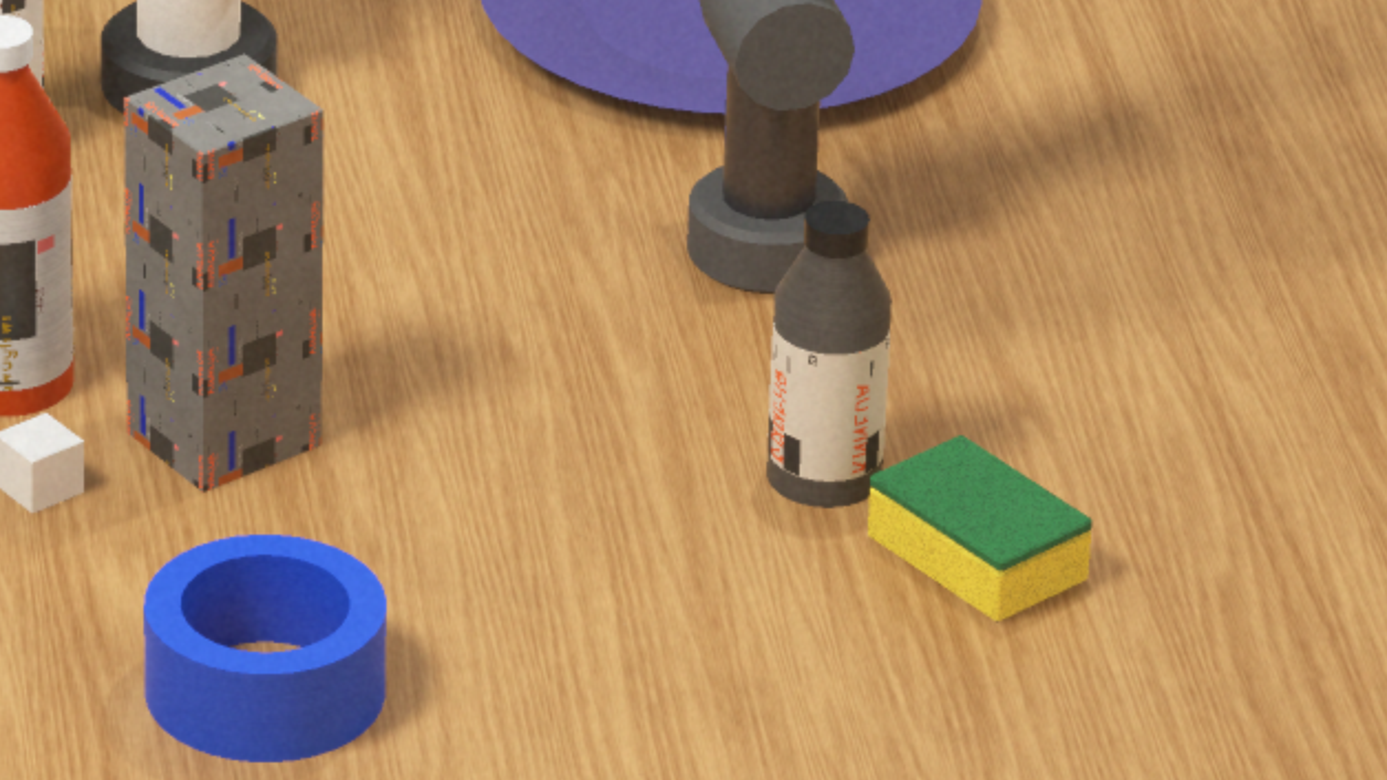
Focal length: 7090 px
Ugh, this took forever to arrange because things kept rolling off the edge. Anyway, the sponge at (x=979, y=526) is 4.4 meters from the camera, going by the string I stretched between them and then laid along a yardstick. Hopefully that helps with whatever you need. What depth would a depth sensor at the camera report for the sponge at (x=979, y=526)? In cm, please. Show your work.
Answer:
Distance from the camera ≈ 440.0 cm (given)
No estimate is needed, so the answer is 440.0 cm.
